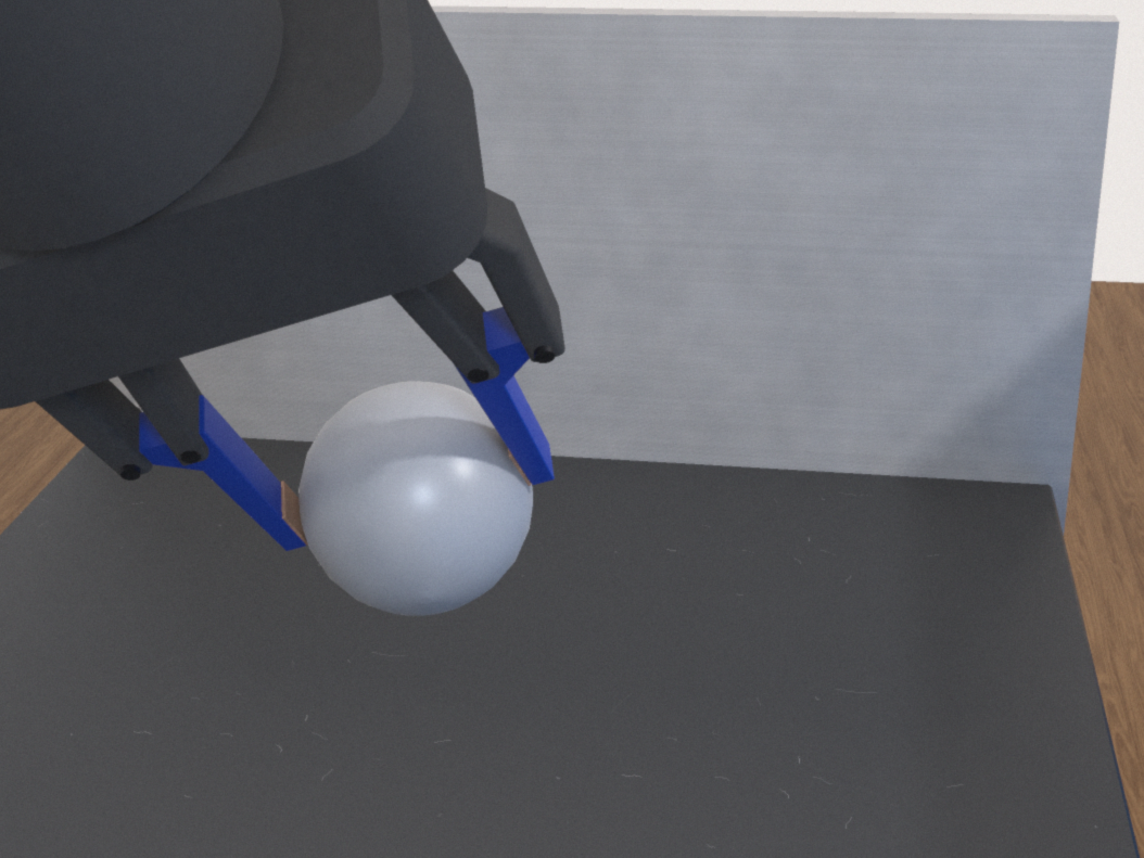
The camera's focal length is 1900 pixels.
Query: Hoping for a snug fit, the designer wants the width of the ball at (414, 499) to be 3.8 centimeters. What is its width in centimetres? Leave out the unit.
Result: 5.2
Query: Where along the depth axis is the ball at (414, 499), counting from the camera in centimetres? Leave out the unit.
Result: 43.3
